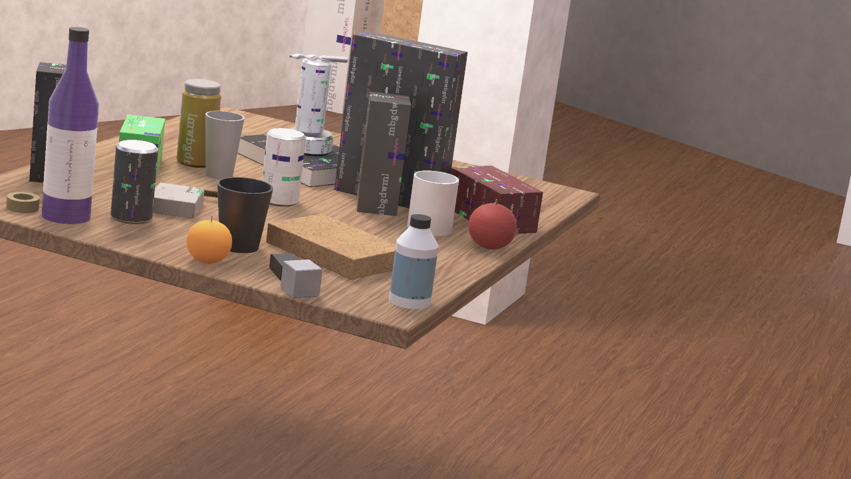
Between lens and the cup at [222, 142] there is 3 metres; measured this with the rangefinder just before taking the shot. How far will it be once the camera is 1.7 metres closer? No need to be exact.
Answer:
It works out to 1.3 metres.
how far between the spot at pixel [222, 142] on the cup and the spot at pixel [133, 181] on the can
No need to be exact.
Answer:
0.3 metres
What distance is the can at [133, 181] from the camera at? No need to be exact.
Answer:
The depth is 2.7 metres.
